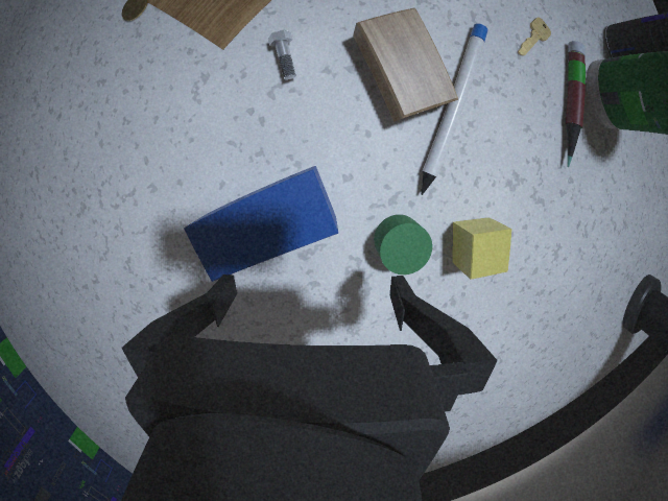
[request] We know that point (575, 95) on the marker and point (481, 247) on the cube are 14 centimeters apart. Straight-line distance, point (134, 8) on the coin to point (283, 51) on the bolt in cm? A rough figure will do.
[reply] 12
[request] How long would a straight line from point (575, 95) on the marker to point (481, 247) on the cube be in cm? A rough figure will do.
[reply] 14
